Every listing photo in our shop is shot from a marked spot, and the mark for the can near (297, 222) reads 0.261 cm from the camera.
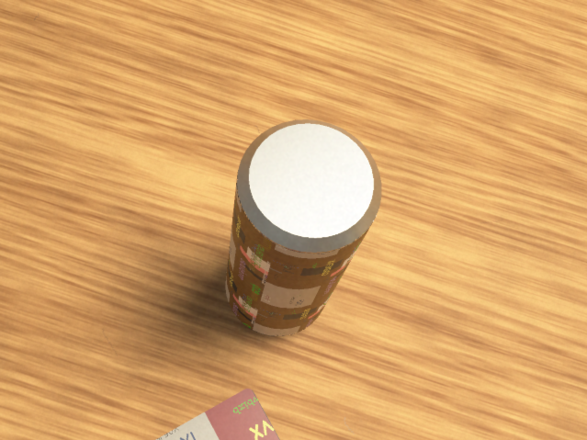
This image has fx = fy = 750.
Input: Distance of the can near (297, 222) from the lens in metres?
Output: It looks closer to 0.261 m, so I'd double-check that 0.261 cm.
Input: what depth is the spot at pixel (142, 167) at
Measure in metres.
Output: 0.408 m
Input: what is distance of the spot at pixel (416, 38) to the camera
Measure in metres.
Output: 0.462 m
